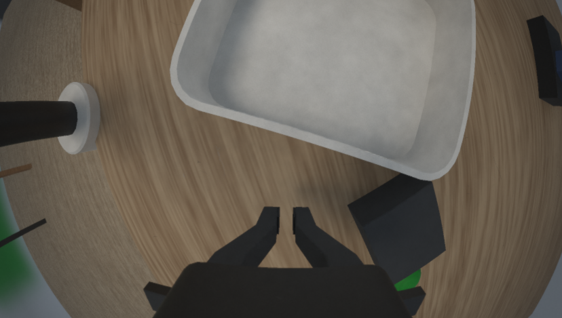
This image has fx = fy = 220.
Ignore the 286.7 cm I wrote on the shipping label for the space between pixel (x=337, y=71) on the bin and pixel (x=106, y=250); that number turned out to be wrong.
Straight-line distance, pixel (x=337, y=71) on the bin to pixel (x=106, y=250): 205.8 cm.
